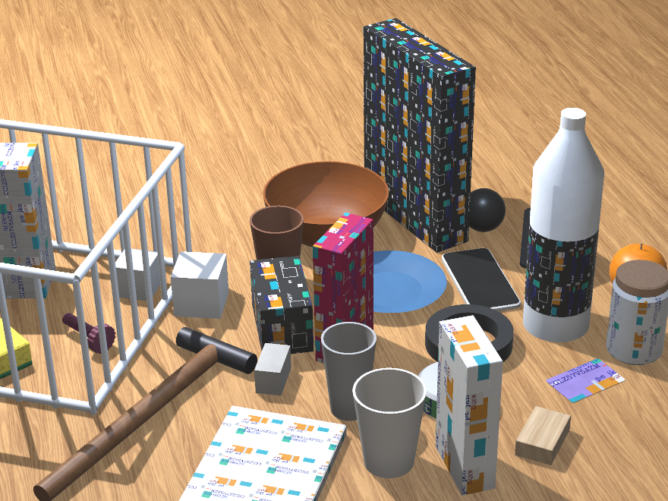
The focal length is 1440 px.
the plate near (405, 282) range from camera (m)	1.98
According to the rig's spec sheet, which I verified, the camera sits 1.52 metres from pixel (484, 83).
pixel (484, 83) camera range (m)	1.52
